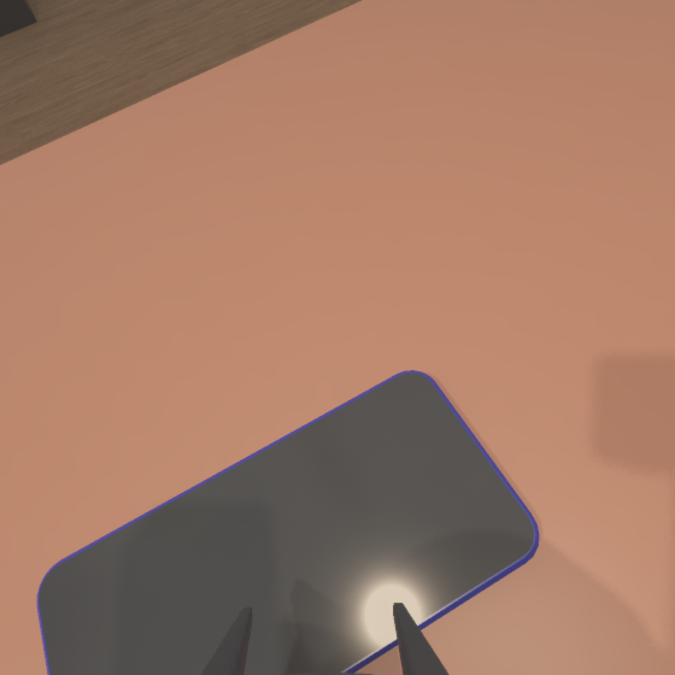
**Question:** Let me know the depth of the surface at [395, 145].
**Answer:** 270 mm

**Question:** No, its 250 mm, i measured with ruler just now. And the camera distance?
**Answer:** 250 mm

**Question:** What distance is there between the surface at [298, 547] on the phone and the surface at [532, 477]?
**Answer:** 78 mm

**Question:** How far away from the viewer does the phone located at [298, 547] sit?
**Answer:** 153 mm

